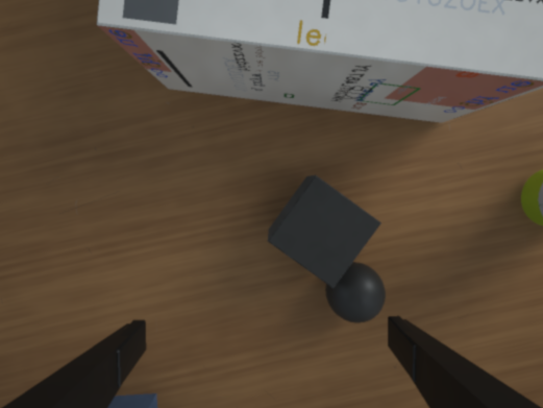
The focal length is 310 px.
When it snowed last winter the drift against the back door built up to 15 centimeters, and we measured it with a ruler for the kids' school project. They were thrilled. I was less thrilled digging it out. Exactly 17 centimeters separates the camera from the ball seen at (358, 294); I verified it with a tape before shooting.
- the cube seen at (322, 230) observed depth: 16 centimeters
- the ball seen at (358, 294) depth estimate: 17 centimeters
